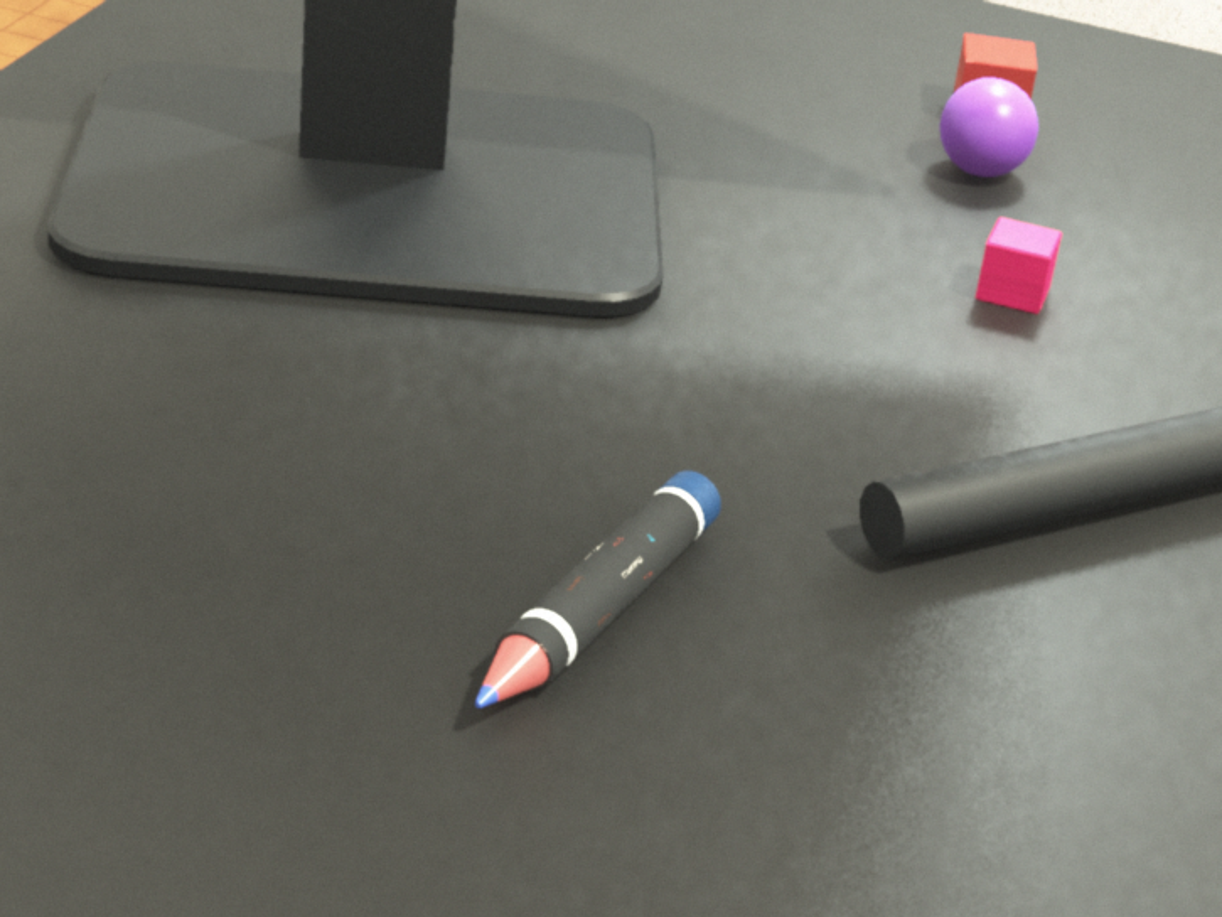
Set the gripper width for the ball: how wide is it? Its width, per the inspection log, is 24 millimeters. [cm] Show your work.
True size = 2.4 cm (from the question)
Answer: 2.4 cm
